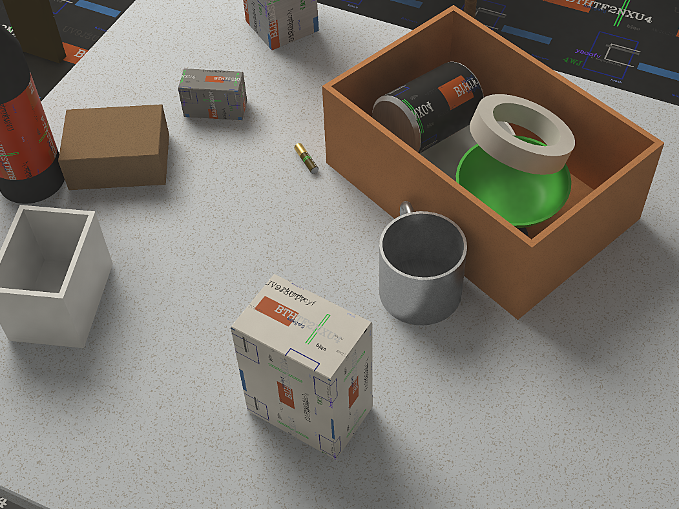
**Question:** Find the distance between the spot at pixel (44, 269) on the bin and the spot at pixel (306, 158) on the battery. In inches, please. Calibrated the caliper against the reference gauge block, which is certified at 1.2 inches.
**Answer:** roughly 12.4 inches

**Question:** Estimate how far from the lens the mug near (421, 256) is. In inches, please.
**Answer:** roughly 42.4 inches

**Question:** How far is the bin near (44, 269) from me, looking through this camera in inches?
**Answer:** roughly 42.8 inches

